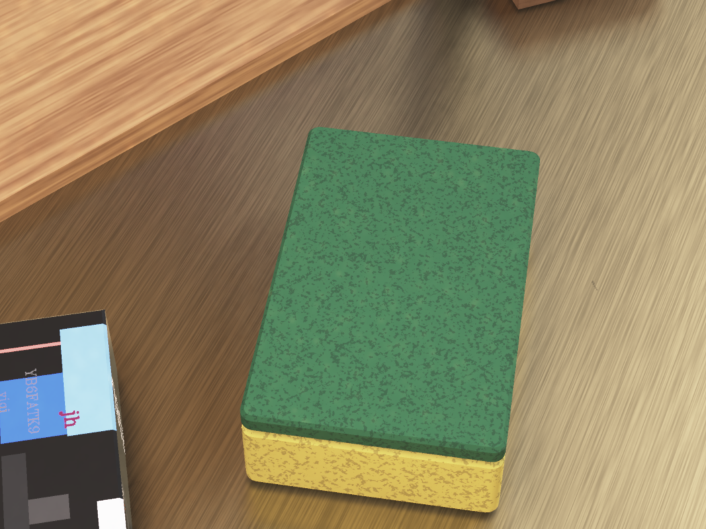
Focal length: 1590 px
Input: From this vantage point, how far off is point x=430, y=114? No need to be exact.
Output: 49 cm
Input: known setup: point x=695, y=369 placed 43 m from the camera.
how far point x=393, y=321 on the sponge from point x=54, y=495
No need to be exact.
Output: 9 cm
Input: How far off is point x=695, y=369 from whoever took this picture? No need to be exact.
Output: That 43 m doesn't fit this picture. I'd estimate 43 cm.
